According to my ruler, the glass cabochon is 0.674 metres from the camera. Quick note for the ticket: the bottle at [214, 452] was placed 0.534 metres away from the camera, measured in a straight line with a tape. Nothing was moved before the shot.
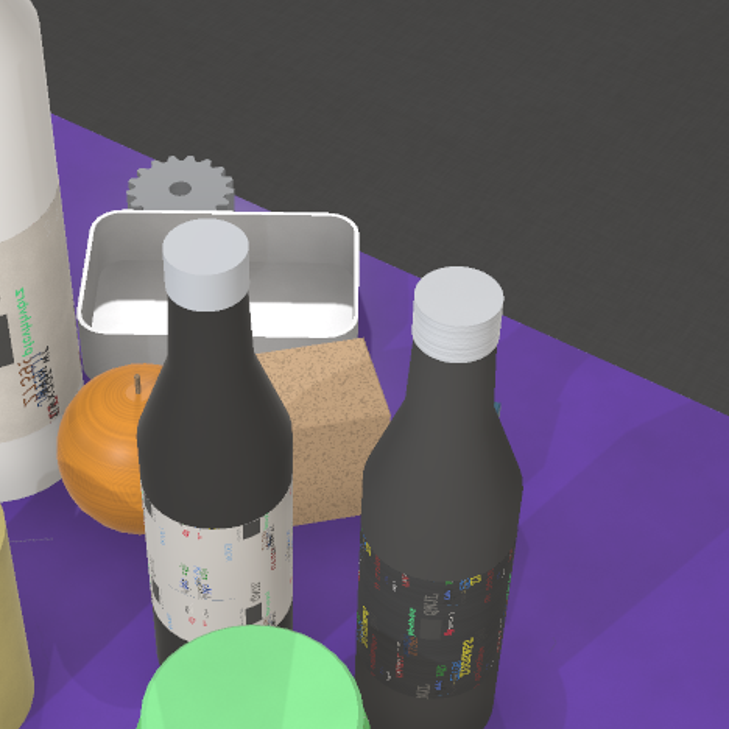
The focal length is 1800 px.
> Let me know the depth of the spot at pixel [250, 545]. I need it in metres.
about 0.562 metres
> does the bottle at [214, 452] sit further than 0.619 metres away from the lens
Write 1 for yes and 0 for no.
0
